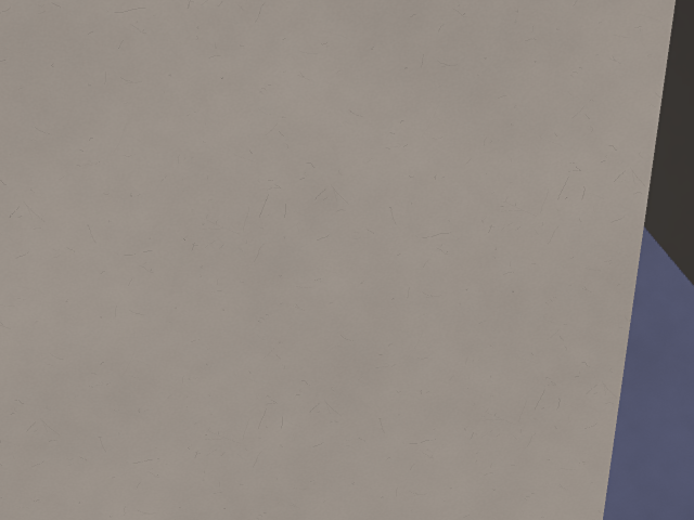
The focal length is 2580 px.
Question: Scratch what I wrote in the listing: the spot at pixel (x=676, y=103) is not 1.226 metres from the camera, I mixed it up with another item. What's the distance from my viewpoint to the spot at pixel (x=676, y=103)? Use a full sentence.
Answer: The scene depth at the spot at pixel (x=676, y=103) is 2.058 metres.

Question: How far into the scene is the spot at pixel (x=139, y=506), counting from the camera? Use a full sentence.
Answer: The camera sees the spot at pixel (x=139, y=506) at a depth of 0.747 metres.

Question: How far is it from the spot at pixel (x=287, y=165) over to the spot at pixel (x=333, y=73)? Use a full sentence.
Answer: The 3D distance between the spot at pixel (x=287, y=165) and the spot at pixel (x=333, y=73) comes to 0.031 metres.

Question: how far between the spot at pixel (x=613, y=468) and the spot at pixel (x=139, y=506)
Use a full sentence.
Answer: The direct distance between the spot at pixel (x=613, y=468) and the spot at pixel (x=139, y=506) works out to 0.578 metres.

